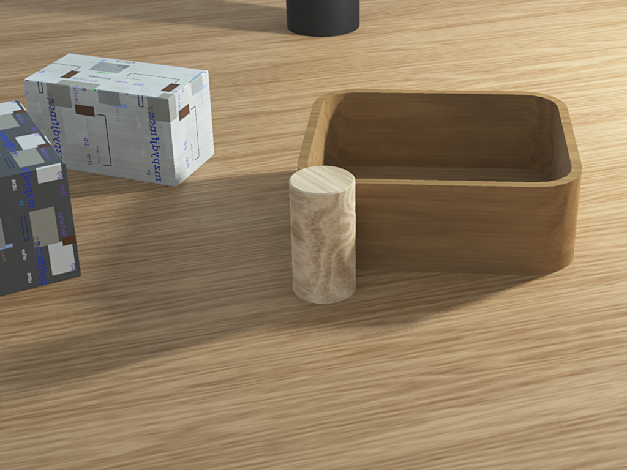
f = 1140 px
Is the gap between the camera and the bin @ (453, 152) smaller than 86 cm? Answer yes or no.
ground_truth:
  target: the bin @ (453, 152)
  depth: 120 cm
No
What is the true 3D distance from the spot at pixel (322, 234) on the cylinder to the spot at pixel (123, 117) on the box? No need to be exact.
Around 33 cm
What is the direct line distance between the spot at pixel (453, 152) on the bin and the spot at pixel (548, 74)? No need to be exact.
Around 32 cm
